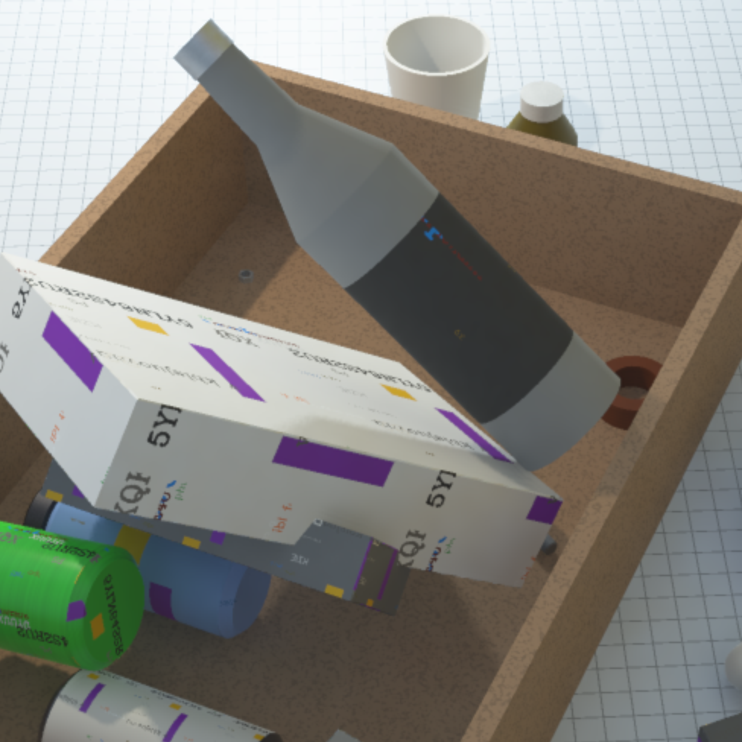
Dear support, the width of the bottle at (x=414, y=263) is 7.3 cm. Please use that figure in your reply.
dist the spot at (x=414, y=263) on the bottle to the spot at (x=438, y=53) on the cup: 45.8 cm.
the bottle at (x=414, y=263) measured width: 7.3 cm.
